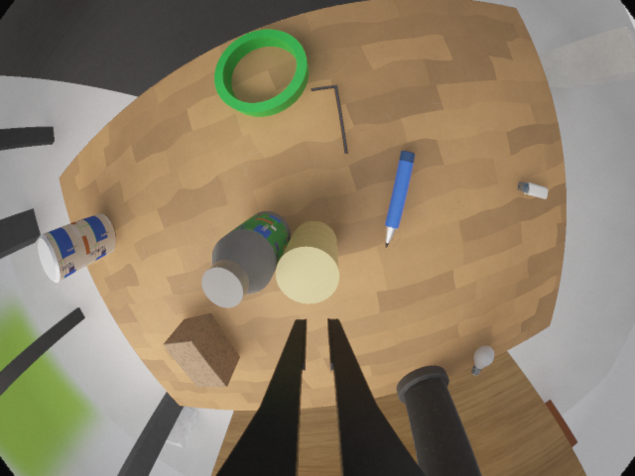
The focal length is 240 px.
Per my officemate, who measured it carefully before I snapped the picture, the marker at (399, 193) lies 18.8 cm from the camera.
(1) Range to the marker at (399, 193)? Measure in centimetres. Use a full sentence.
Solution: The marker at (399, 193) sits 18.8 cm from the camera.
